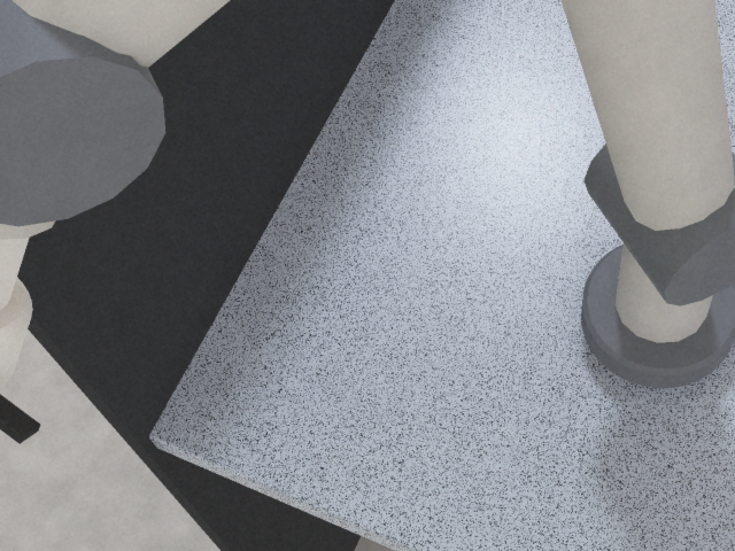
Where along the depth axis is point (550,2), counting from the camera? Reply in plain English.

About 1171 mm from the camera.

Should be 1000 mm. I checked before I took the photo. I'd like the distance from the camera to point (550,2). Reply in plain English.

I'll go with the given 1000 mm.

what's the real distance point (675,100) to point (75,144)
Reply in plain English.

It comes to 277 mm.

